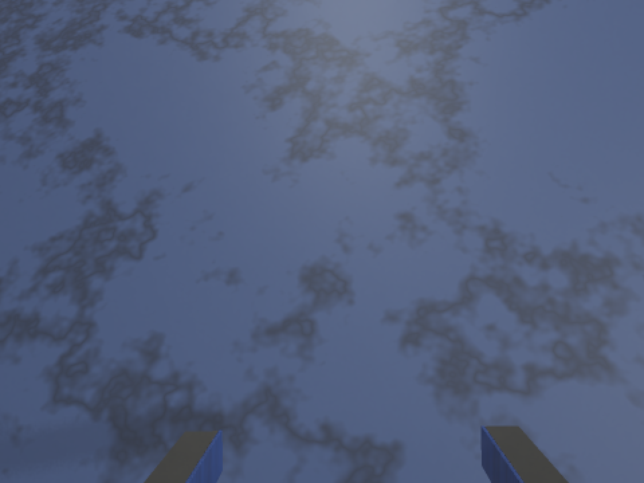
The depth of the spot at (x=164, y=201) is 28 centimetres.
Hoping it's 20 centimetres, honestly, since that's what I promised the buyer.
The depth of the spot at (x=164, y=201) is 28 centimetres.
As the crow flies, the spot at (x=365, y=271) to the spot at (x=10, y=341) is 15 centimetres.
